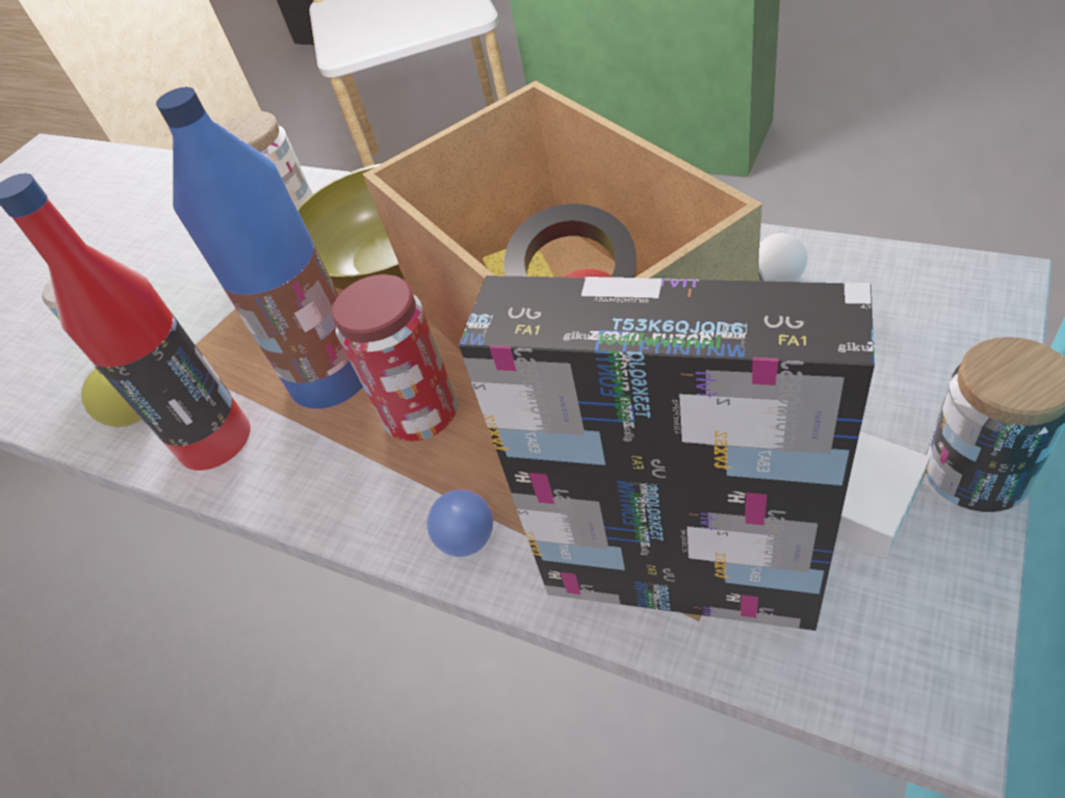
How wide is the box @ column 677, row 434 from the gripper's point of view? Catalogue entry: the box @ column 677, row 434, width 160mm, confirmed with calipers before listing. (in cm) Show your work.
Actual size = 16.0 cm, as given
So the width is 16.0 cm.
